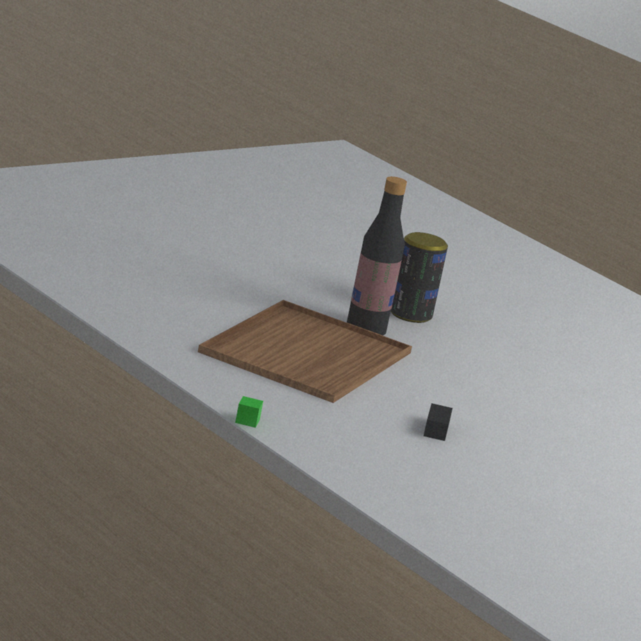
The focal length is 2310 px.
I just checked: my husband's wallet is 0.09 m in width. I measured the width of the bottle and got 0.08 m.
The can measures 0.08 m across.
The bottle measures 0.08 m across.
